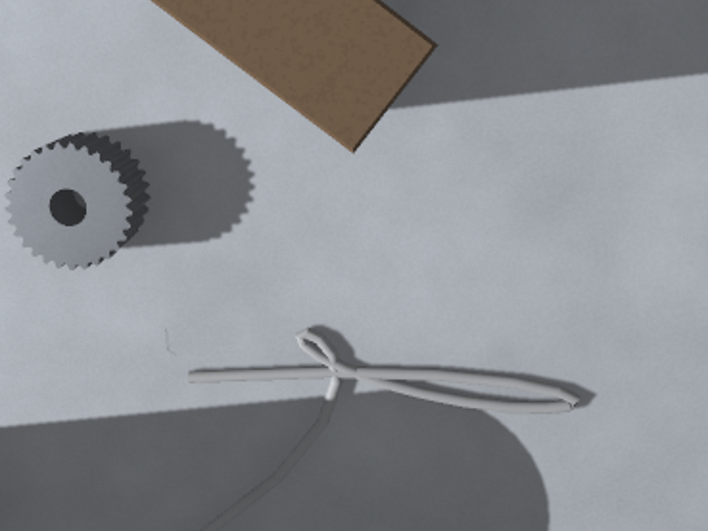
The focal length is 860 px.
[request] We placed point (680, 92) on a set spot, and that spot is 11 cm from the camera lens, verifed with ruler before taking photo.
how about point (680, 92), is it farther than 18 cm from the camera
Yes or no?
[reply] no
